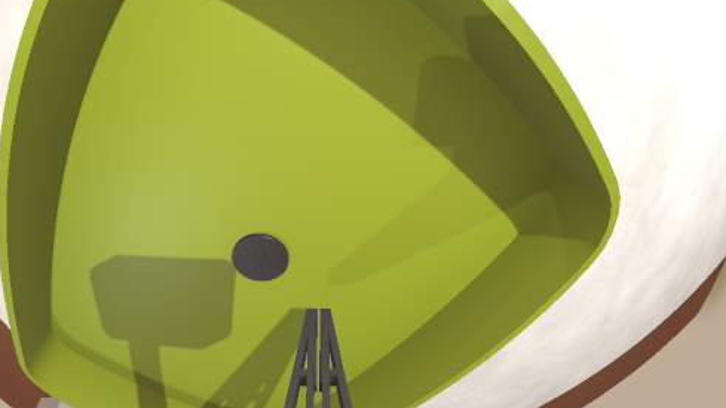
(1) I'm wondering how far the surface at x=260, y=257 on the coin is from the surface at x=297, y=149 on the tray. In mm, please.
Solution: About 45 mm, straight-line.
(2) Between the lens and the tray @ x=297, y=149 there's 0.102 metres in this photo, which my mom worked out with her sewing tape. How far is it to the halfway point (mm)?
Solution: That comes to 51 mm.
